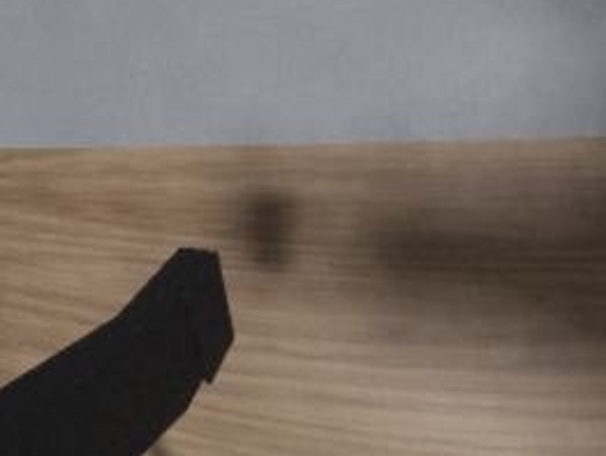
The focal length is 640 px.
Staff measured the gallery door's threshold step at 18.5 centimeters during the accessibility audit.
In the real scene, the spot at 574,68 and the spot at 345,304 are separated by 7.9 centimeters, point to point.
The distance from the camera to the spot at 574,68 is 12.5 centimeters.
